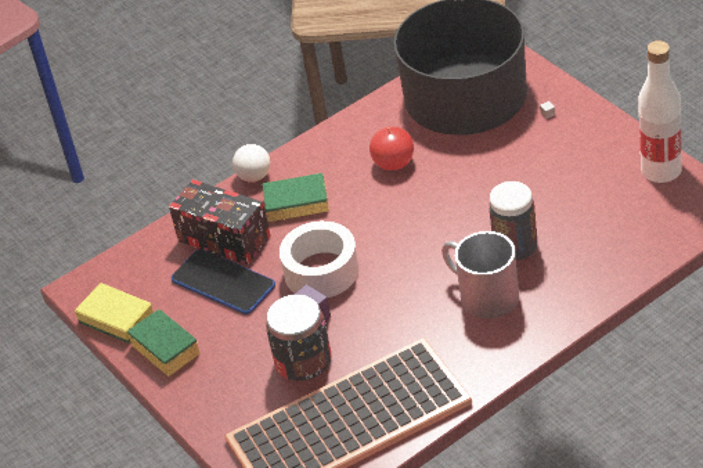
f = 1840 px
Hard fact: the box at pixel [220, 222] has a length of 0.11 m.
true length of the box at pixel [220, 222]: 0.11 m
